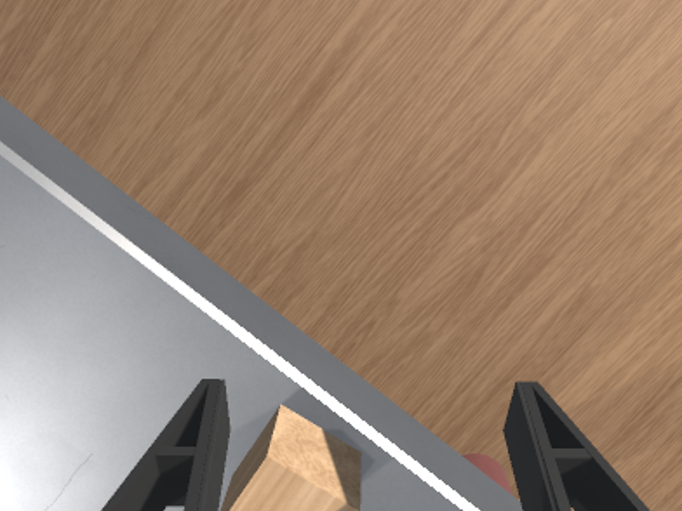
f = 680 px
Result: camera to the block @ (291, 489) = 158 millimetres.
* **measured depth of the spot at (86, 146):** 827 millimetres.
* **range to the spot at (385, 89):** 796 millimetres.
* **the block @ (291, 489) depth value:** 158 millimetres.
